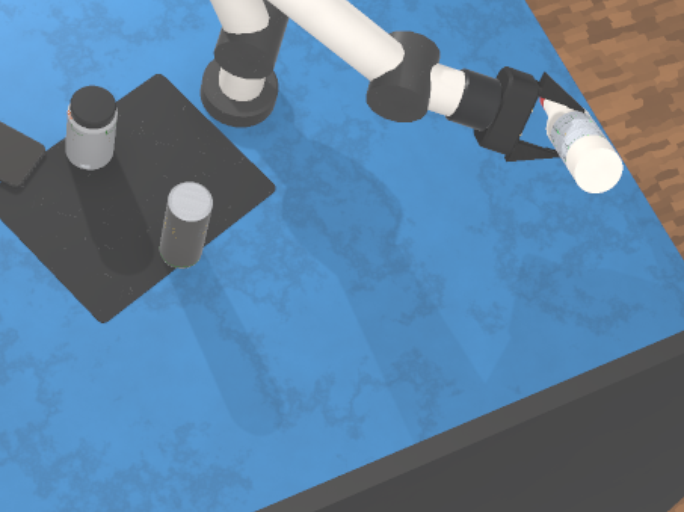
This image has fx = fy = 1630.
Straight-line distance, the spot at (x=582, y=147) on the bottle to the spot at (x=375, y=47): 0.28 metres.
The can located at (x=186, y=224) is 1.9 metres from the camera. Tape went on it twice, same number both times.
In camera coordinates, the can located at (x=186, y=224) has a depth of 1.9 metres.
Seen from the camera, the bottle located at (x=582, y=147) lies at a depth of 1.94 metres.
